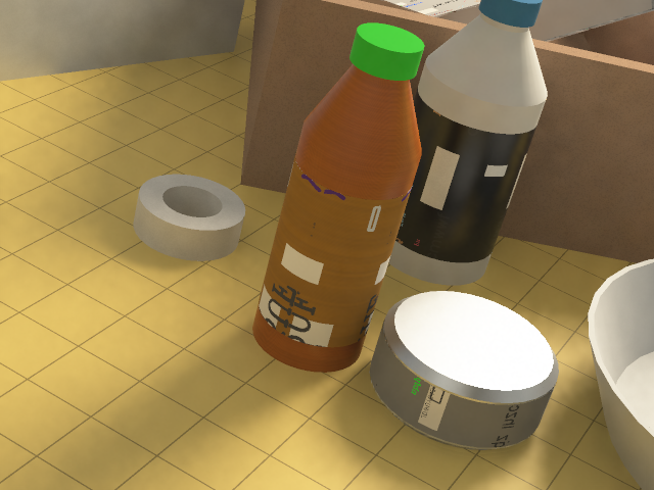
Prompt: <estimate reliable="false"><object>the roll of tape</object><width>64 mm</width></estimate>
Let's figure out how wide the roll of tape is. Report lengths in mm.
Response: 55 mm.

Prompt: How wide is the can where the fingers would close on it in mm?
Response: 83 mm.

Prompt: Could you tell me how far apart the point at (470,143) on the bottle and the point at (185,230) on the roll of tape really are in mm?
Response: 153 mm.

